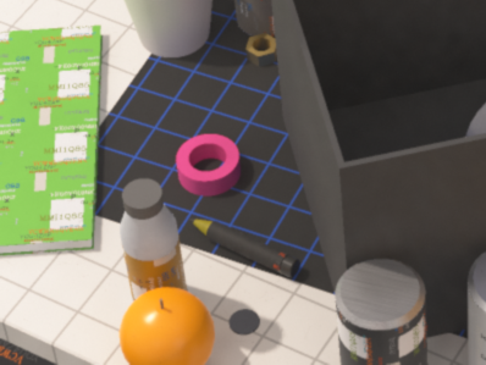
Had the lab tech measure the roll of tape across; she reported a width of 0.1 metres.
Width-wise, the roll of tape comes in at 0.1 metres.
